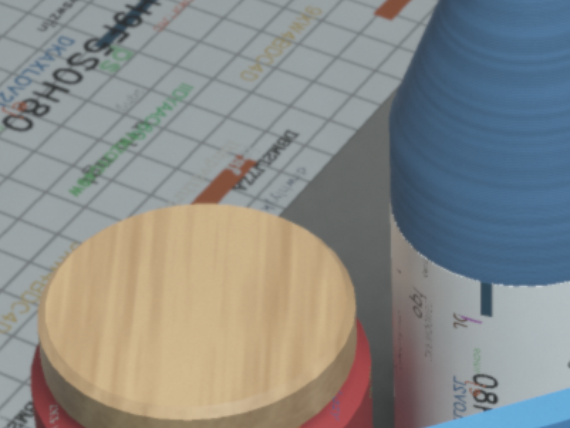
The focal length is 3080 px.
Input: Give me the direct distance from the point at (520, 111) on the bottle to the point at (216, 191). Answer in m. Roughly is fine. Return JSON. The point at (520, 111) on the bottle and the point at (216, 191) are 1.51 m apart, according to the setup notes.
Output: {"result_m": 1.51}
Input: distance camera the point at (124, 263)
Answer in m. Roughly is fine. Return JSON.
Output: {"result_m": 0.71}
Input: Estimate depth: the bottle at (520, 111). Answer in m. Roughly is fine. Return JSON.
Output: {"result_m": 0.65}
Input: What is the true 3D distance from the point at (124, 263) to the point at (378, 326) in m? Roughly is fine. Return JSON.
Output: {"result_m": 0.14}
